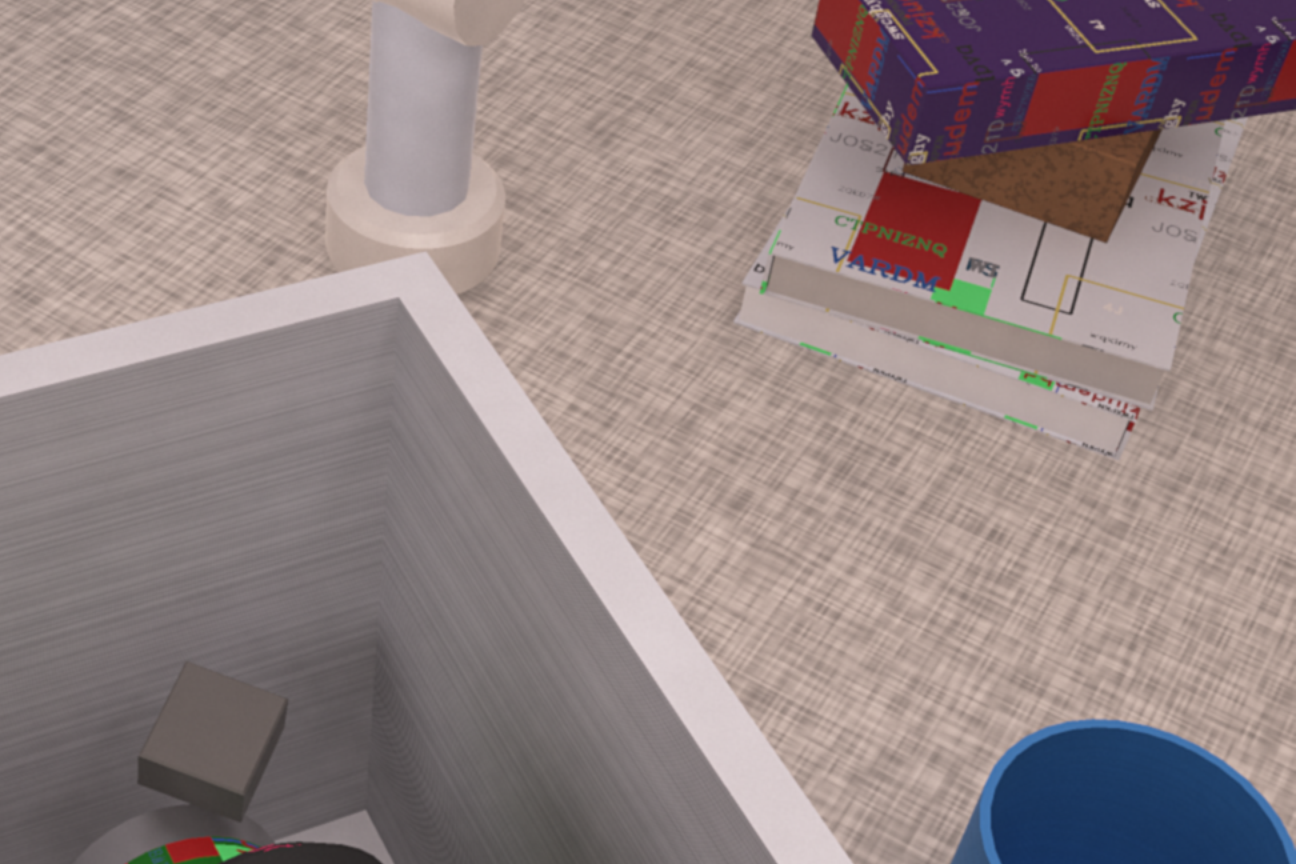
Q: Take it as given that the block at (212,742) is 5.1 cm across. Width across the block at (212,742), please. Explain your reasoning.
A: Physical span = 5.1 cm (as stated)
Answer: 5.1 cm
